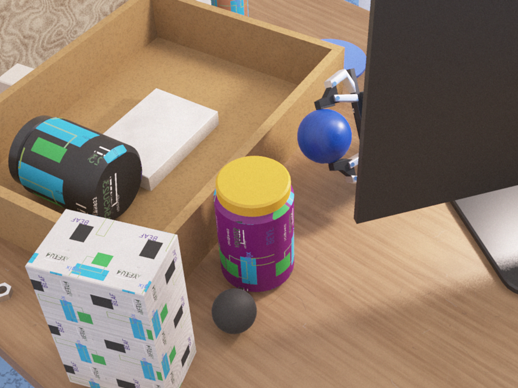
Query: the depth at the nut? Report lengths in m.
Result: Around 0.762 m.
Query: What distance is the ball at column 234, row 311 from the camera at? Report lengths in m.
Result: Around 0.701 m.
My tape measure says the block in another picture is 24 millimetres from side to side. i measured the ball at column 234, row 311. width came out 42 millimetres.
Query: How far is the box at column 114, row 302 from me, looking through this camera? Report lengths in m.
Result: Around 0.581 m.
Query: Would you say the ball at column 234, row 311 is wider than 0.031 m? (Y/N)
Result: Y.
